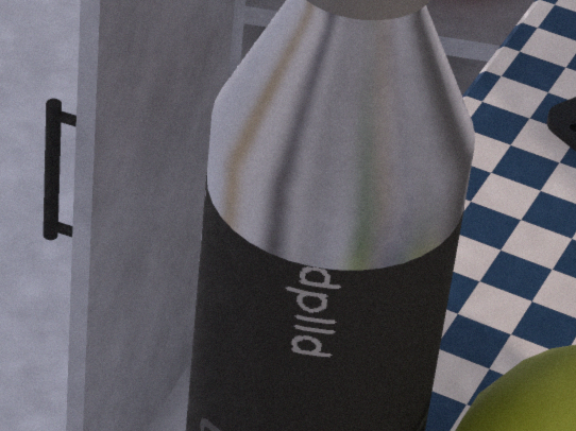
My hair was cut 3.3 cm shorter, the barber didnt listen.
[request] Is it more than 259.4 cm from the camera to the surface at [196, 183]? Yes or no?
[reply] No
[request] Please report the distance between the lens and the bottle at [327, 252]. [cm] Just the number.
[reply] 46.2
